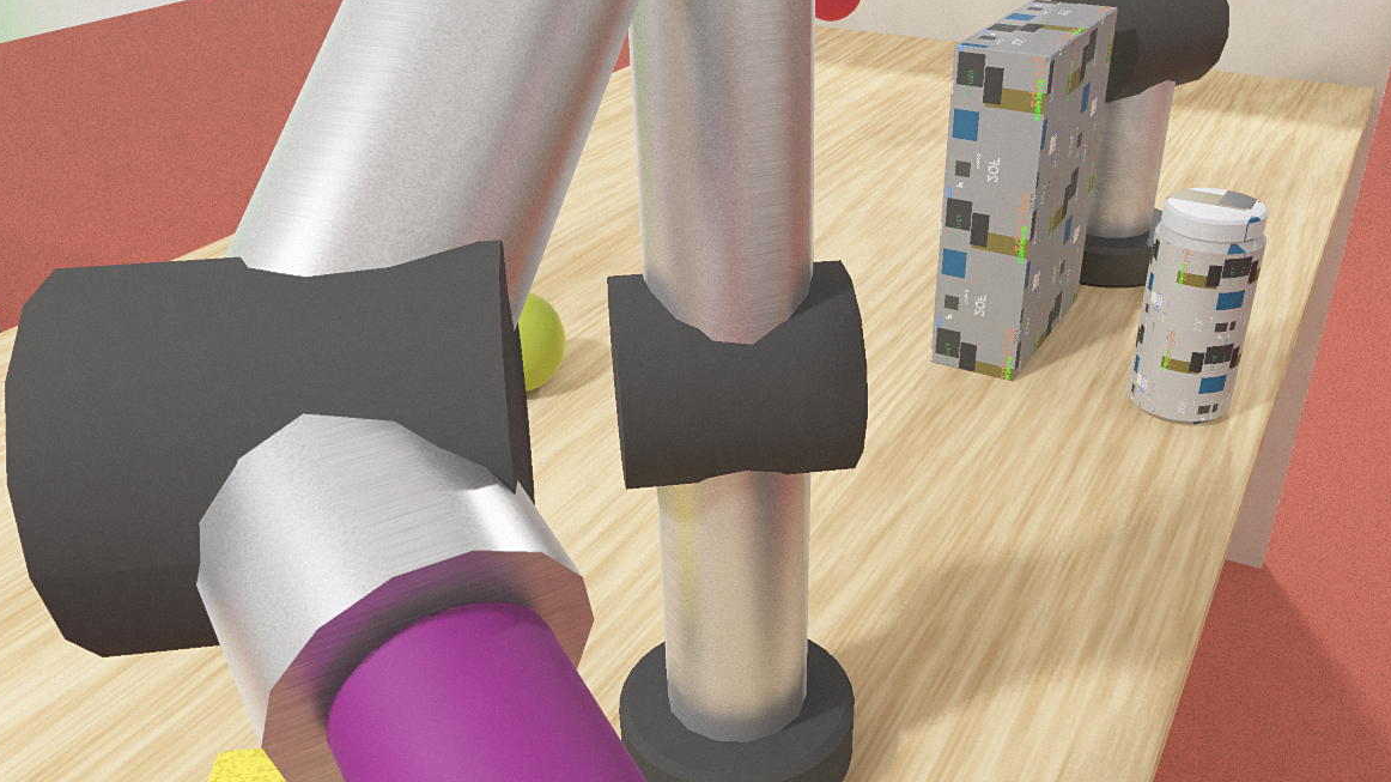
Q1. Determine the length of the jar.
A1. 152 millimetres

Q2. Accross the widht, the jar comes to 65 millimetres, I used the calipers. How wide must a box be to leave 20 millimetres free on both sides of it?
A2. 105 millimetres

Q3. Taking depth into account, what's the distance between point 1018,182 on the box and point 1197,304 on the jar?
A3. 139 millimetres

